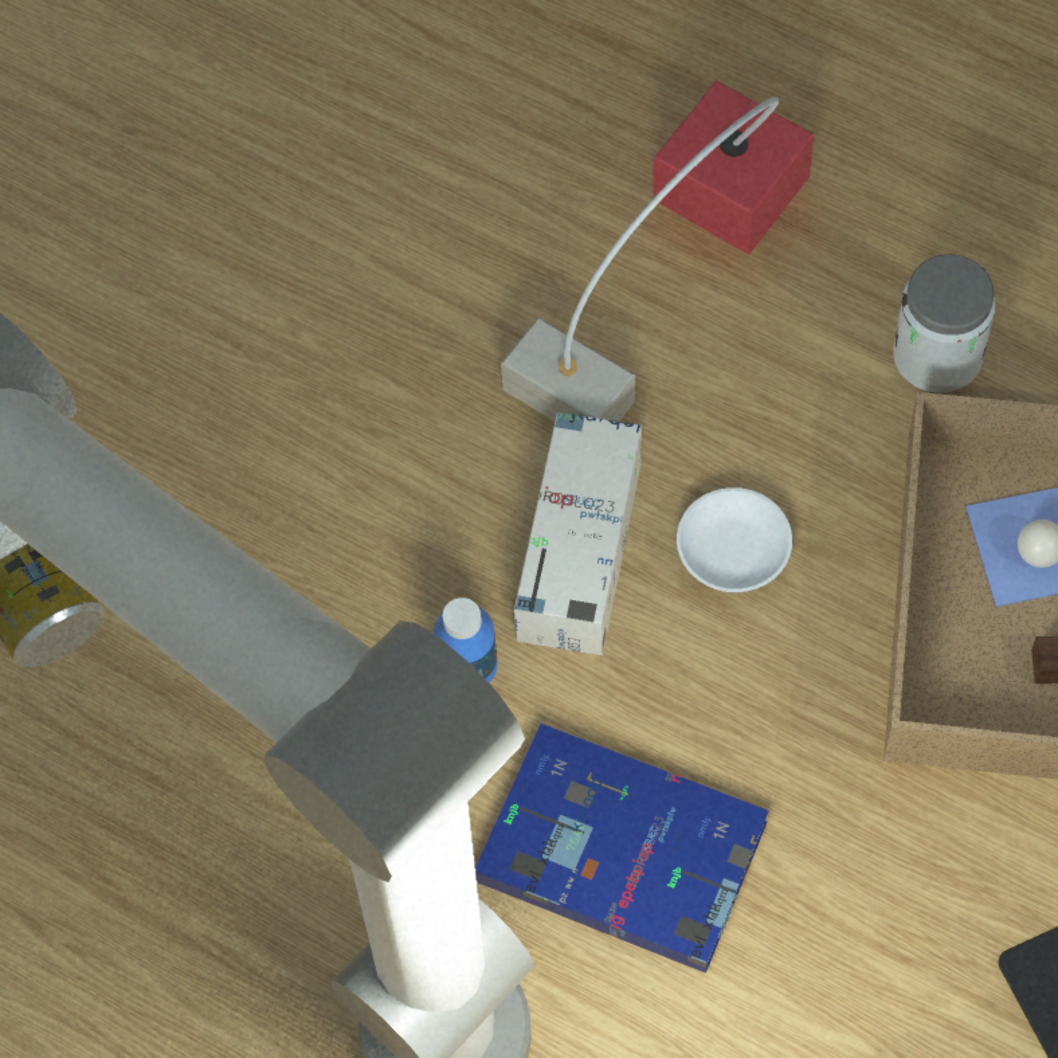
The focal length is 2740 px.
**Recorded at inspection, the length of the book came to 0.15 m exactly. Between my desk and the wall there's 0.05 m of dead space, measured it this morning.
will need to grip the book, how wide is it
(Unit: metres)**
0.1 m

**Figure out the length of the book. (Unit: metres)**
0.15 m end to end.

